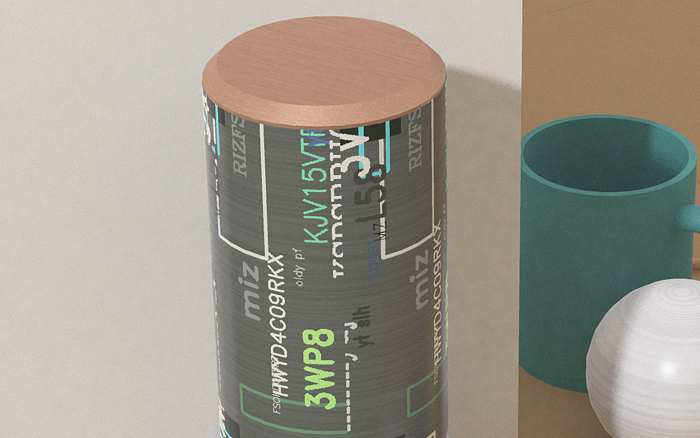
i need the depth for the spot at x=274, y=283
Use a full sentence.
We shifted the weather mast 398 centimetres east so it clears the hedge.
The camera is separated from the spot at x=274, y=283 by 71.2 centimetres.
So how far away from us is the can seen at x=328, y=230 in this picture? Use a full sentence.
The distance between the lens and the can seen at x=328, y=230 is 70.1 centimetres.
